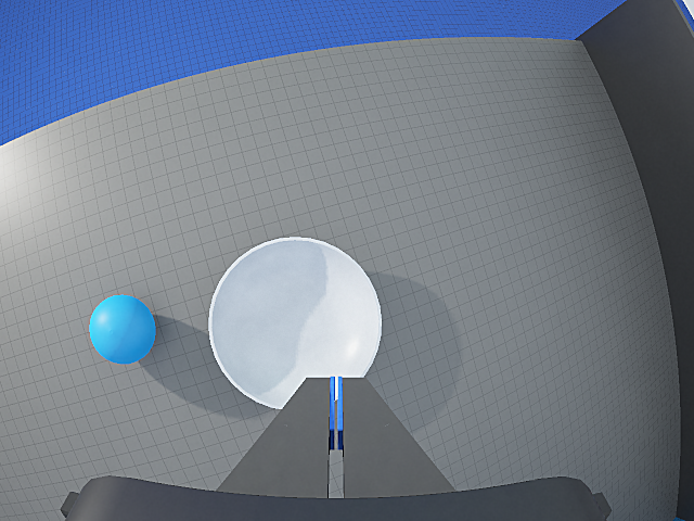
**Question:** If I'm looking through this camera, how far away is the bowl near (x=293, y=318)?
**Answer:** 40.3 centimeters

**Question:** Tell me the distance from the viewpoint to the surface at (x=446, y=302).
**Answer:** 45.2 centimeters

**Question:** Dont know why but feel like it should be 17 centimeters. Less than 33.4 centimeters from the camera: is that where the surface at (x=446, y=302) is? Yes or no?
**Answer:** no

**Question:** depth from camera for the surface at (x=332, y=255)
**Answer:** 39.1 centimeters

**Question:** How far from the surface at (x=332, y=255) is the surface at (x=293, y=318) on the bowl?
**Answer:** 7.7 centimeters

